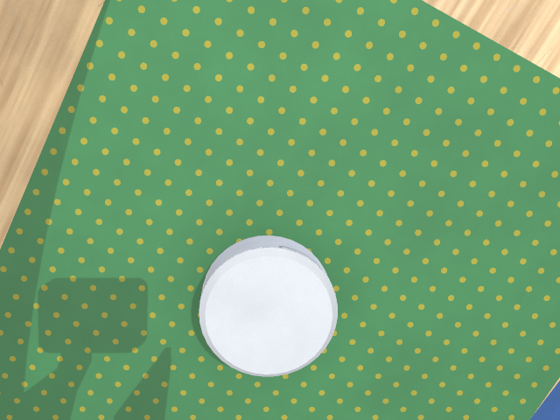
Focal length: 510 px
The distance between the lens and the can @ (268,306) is 12 inches.
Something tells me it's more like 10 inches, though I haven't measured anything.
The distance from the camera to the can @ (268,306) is 12 inches.
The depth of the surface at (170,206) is 13 inches.
